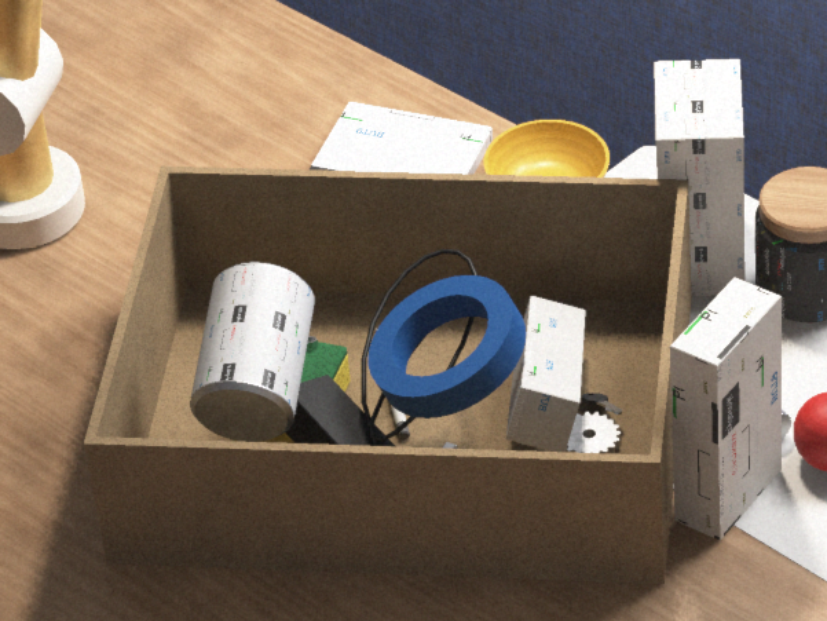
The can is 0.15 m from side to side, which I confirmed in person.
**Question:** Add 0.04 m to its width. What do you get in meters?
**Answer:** 0.19 m

